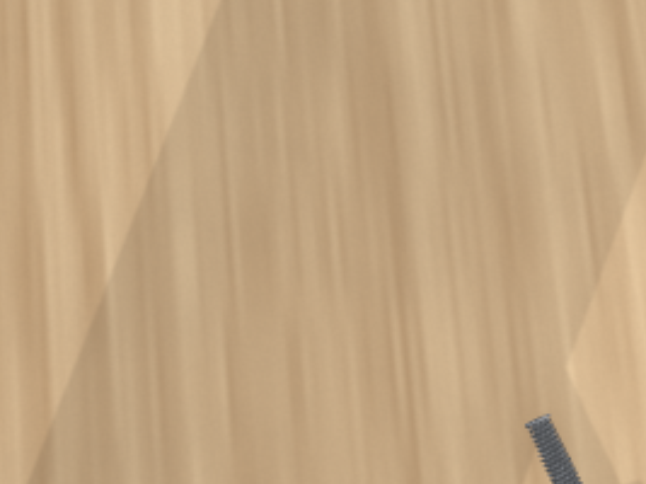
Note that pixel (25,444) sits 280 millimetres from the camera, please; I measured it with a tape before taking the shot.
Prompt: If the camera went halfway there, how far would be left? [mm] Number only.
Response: 140

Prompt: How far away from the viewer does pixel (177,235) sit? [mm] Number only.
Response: 286

